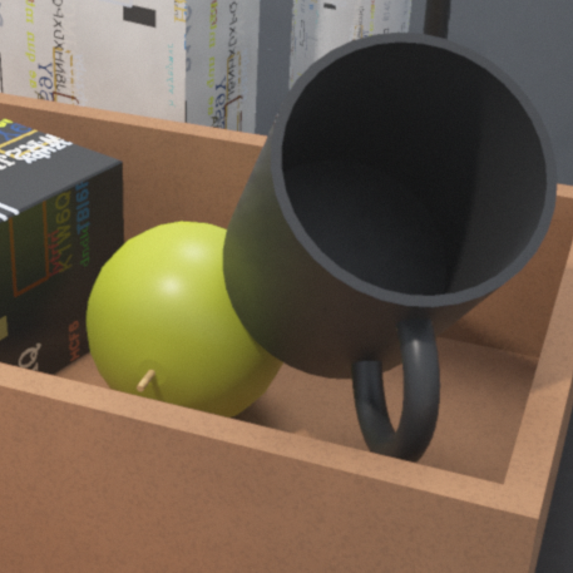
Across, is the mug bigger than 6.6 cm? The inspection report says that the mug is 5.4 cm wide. No
